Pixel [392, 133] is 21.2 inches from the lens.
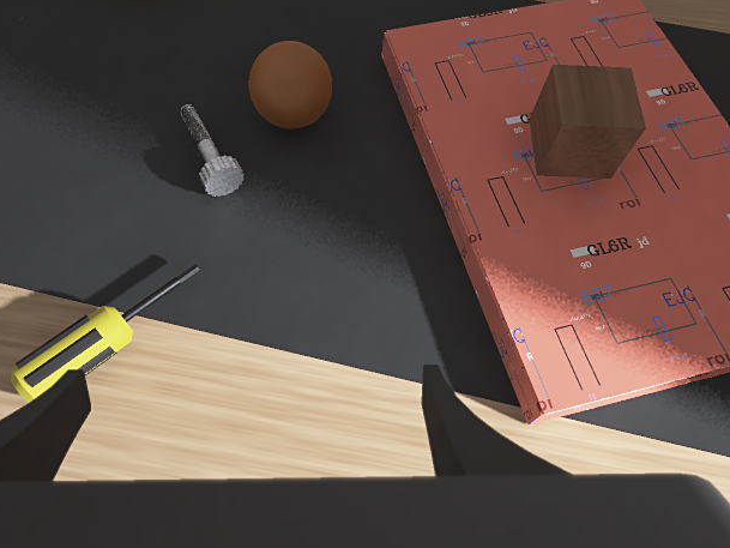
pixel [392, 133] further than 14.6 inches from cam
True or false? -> True
